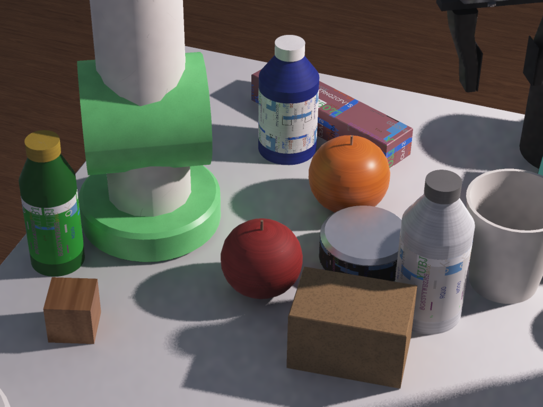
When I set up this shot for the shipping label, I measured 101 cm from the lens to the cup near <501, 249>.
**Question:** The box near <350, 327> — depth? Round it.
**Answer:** 95 cm

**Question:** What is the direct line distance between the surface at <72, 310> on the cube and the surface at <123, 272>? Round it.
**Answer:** 10 cm

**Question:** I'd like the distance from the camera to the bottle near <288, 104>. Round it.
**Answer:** 117 cm

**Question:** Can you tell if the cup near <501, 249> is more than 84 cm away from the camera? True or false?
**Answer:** true

